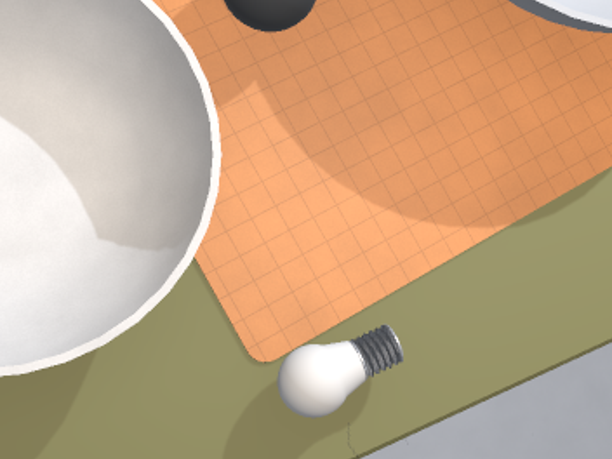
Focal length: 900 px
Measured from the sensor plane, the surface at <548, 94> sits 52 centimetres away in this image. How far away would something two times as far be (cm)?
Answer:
104 centimetres
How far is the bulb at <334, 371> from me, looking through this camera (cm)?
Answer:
about 43.6 centimetres
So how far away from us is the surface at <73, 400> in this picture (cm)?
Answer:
about 44.9 centimetres
